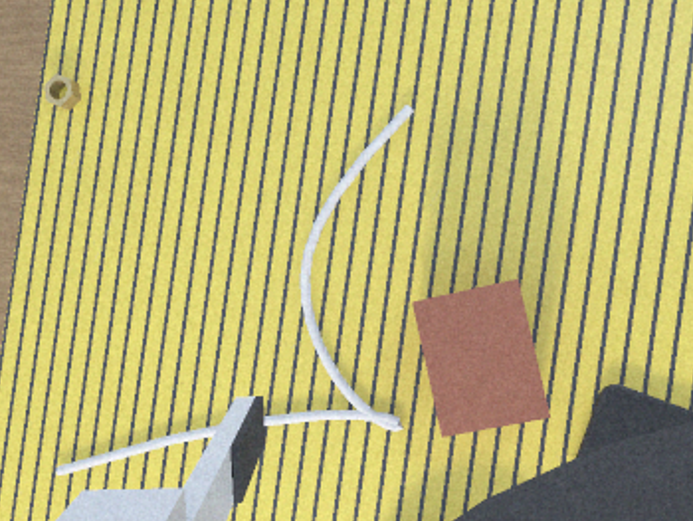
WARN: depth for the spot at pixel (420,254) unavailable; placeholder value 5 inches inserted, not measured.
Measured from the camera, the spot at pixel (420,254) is 15 inches away.
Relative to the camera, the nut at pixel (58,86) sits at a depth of 17 inches.
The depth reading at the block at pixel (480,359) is 12 inches.
